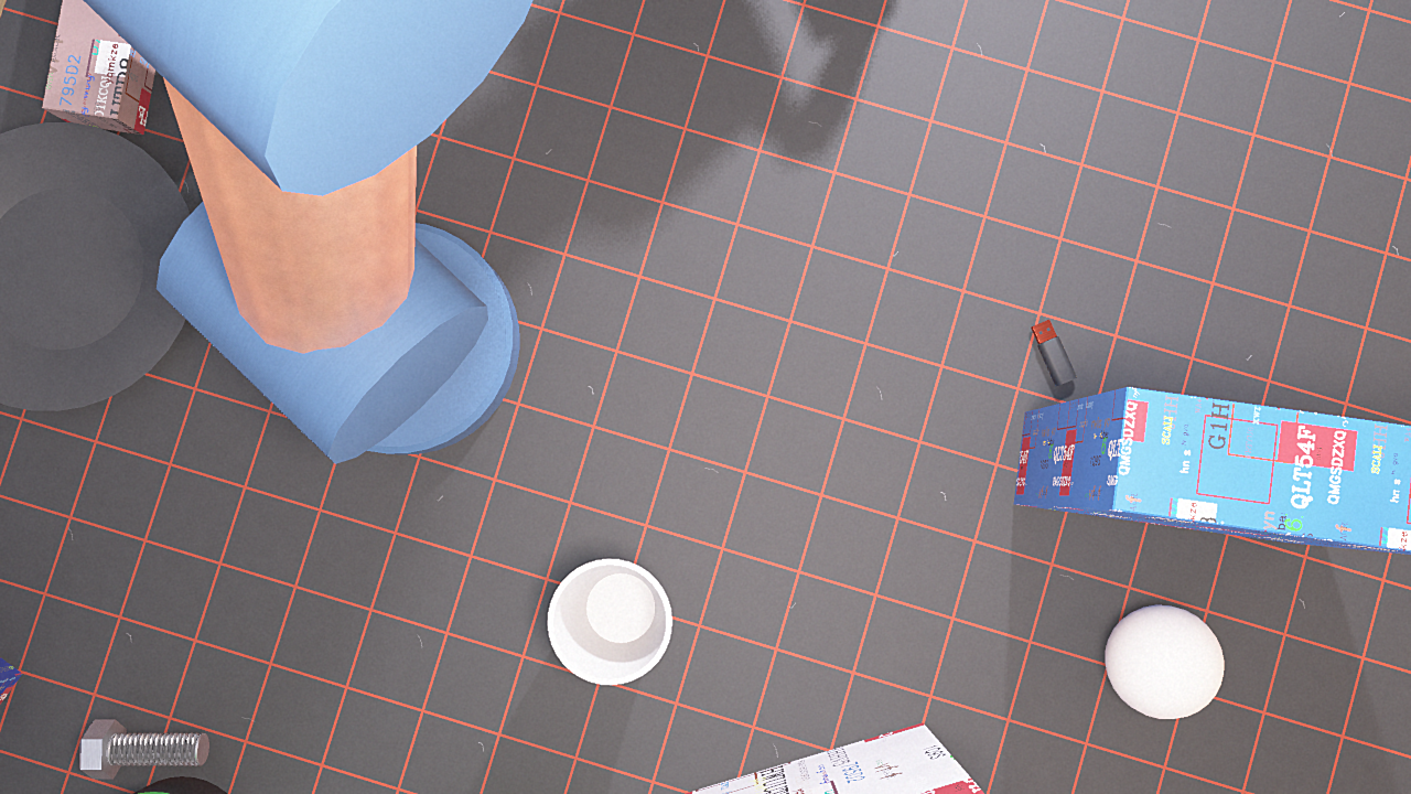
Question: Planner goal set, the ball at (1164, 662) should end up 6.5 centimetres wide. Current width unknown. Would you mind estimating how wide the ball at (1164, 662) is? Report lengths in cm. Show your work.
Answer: Depth: about 73.1 cm
Endpoints: (1105, 662), (1223, 662)
Apparent span = 1223 - 1105 = 118 px
Focal length: about 1250 px
Real span = depth * apparent span / focal length = 73.1 * 118 / 1250 = 6.9 cm
